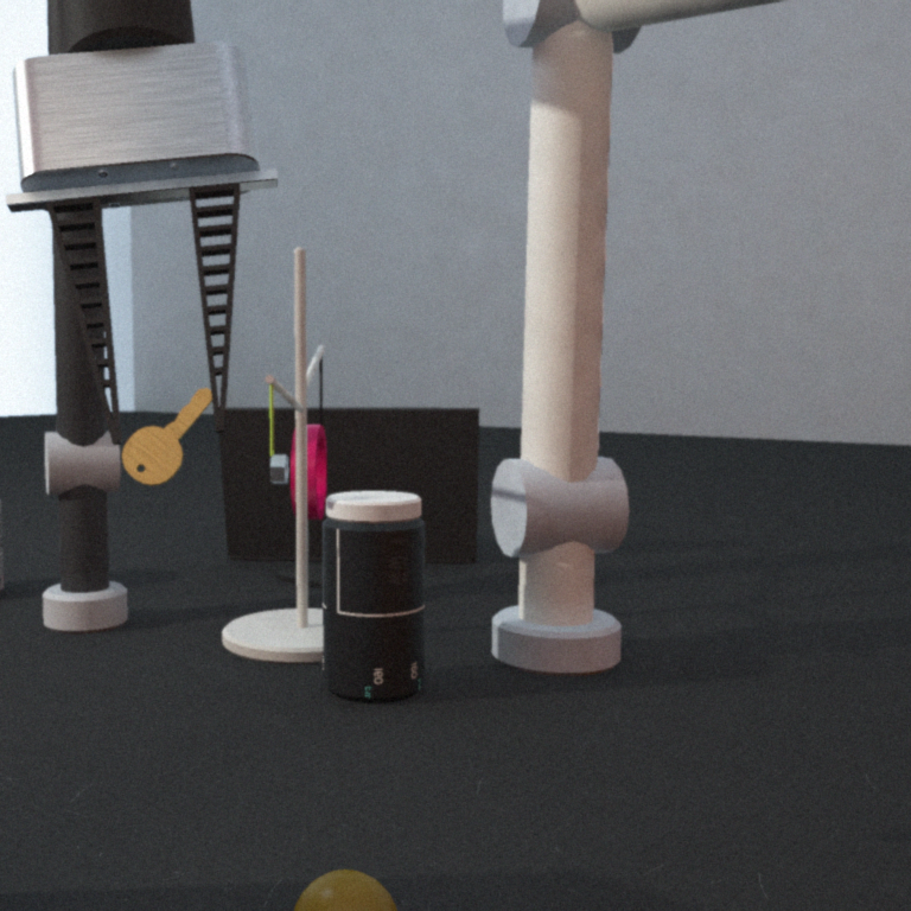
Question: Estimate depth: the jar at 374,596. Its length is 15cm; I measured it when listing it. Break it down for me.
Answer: Real span = 15.0 cm (your figure)
Edges: (373, 491), (373, 702)
Apparent span = 702 − 491 = 211 px
Focal length ≈ 1000 px
Depth = focal length × real span ÷ apparent span = 1000 × 15.0 ÷ 211 = 71.1 cm
